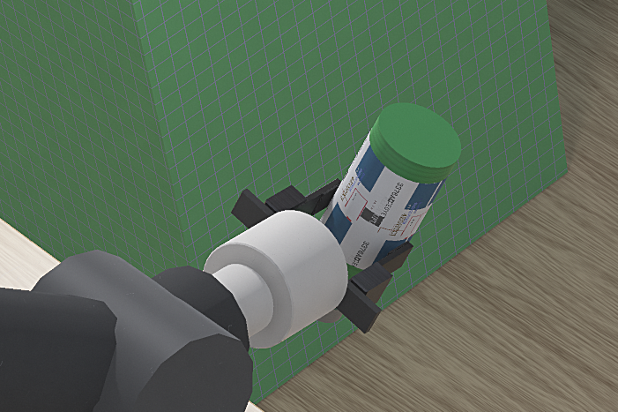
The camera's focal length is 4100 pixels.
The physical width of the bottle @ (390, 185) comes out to 0.06 metres.
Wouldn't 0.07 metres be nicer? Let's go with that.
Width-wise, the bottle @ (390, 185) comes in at 0.06 metres.
